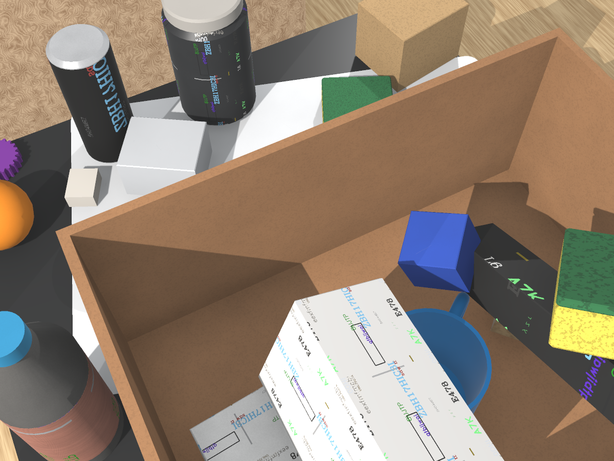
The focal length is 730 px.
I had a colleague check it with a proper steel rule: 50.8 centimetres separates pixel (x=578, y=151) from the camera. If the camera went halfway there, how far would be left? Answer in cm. 25.4 centimetres
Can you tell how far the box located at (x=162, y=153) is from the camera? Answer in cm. 56.8 centimetres
